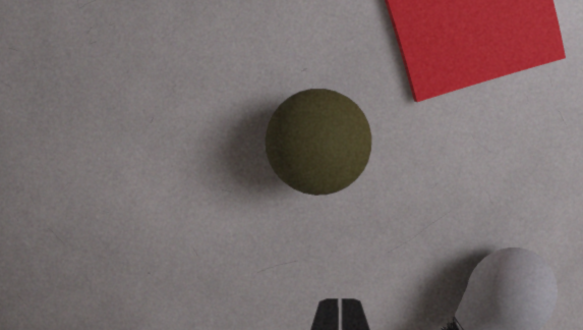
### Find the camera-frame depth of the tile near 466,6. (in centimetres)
15.6 cm or so.

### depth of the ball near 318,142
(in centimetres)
Somewhere near 13.2 cm.

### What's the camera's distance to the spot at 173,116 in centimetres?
The depth is 17 cm.

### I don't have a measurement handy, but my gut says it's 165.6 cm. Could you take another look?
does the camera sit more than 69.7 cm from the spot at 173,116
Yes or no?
no

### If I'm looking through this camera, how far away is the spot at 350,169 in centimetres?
Roughly 13.8 cm from the viewpoint.

